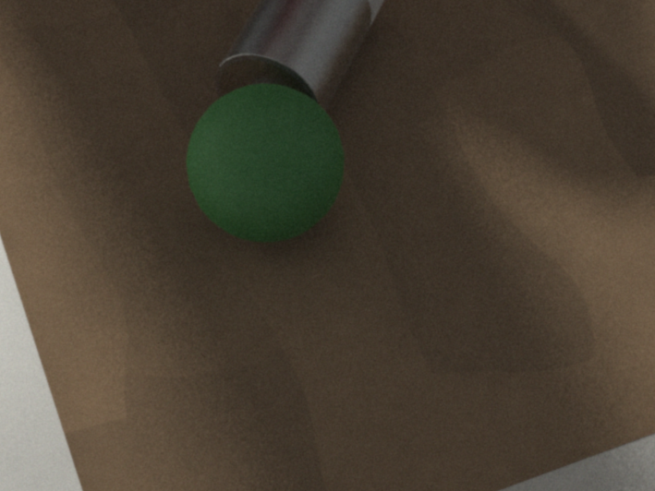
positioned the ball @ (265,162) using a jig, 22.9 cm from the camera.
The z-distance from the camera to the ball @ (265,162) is 22.9 cm.
